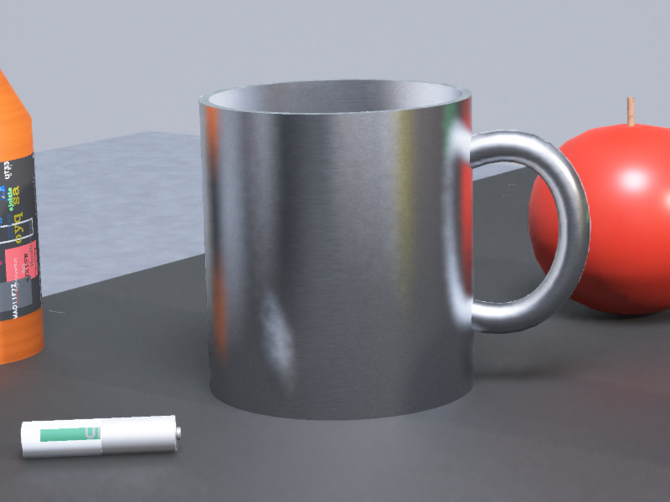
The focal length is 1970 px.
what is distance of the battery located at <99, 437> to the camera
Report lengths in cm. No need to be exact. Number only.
56
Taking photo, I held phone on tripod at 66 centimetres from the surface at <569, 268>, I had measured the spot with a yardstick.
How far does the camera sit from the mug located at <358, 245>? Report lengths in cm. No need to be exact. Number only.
63
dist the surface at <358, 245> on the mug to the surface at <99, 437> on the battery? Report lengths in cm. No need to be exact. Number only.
10
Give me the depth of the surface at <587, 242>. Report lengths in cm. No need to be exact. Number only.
66
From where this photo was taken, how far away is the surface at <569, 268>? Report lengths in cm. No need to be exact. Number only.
66
